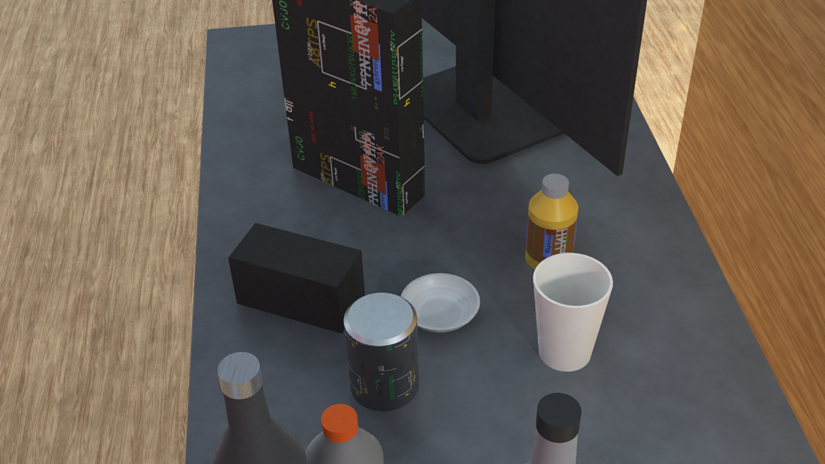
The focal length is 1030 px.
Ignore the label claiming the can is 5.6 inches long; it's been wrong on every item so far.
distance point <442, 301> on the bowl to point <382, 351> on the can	7.7 inches
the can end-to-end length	4.9 inches
